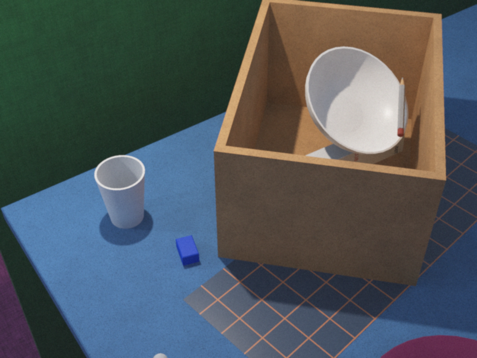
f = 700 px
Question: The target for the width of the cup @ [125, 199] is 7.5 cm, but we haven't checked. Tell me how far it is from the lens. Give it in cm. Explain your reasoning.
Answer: Actual size: about 6.7 cm
Endpoints: (100, 192), (144, 192)
Size in the image = 144 - 100 = 44 px
Depth = focal length * actual size / size in the image = 700 * 6.7 / 44 = 106.6 cm
